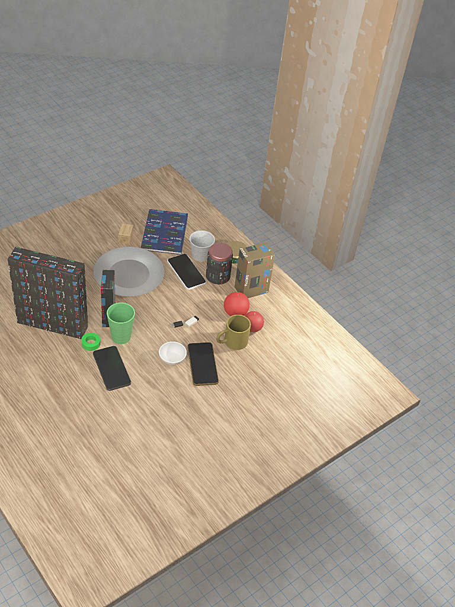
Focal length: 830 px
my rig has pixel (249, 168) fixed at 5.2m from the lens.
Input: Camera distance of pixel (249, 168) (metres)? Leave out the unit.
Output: 5.2
